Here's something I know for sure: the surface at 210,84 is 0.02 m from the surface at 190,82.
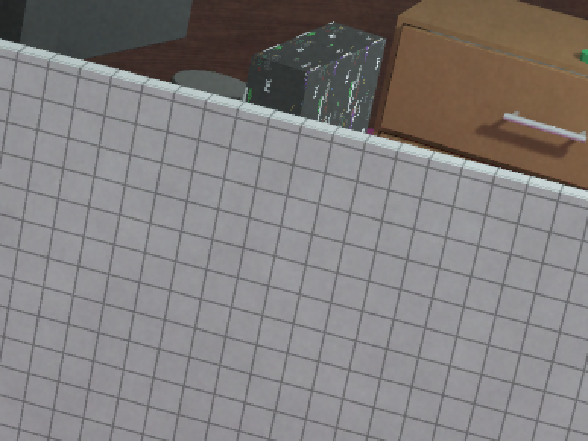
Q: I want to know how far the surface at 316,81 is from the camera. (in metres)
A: 2.1
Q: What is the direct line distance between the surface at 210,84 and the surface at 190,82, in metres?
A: 0.02
